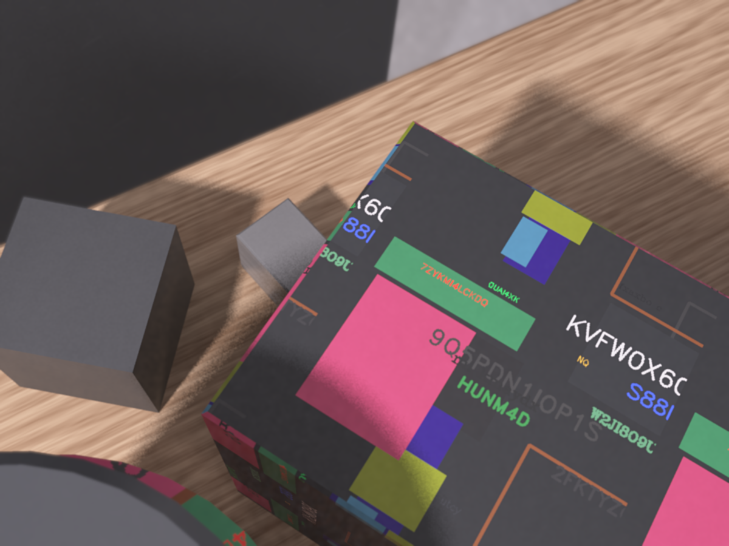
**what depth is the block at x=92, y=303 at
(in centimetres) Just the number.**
19.1

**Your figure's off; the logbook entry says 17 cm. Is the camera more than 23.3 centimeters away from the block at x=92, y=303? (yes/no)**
no

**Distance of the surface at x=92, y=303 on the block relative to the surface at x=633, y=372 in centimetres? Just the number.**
10.4

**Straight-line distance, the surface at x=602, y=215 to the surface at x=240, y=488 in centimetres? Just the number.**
11.5

